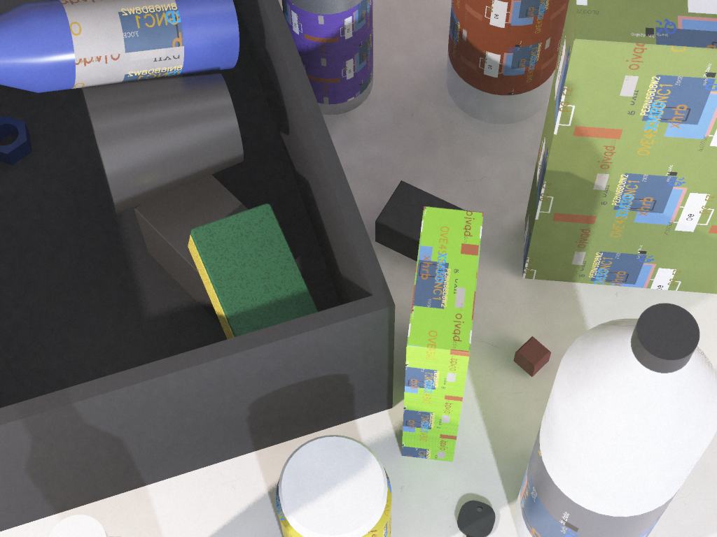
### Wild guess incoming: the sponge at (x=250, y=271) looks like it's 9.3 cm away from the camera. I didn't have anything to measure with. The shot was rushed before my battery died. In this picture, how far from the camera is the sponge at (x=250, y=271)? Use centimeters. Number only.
87.5

